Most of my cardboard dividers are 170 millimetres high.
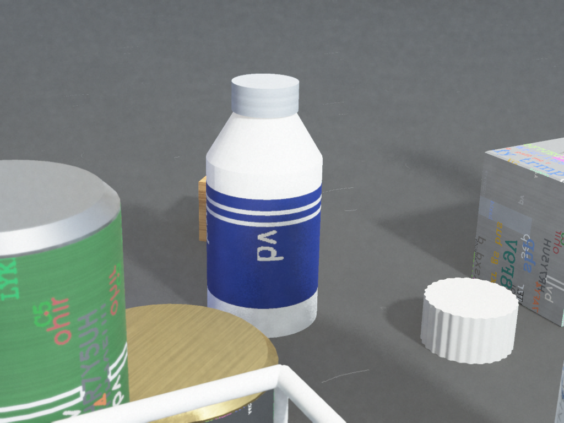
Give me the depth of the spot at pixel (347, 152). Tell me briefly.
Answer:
Estimated at 697 millimetres.
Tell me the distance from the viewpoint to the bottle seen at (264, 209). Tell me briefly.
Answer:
About 398 millimetres.
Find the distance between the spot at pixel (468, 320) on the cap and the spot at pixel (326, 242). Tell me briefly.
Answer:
~147 millimetres
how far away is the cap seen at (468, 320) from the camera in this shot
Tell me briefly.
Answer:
396 millimetres.
